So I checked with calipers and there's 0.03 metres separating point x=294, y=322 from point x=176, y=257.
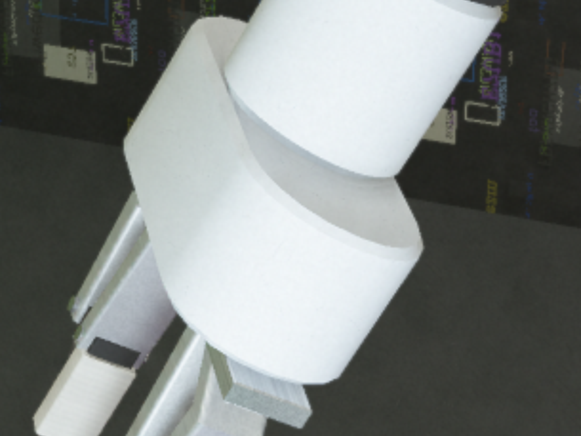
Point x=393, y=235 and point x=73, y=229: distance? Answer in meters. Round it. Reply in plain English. As the crow flies, point x=393, y=235 to point x=73, y=229 is 2.74 metres.
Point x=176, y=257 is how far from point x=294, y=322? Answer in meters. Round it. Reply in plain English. The vector from point x=294, y=322 to point x=176, y=257 has a length of 0.03 metres.
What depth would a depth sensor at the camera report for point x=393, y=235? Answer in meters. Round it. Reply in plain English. The camera sees point x=393, y=235 at a depth of 0.42 metres.
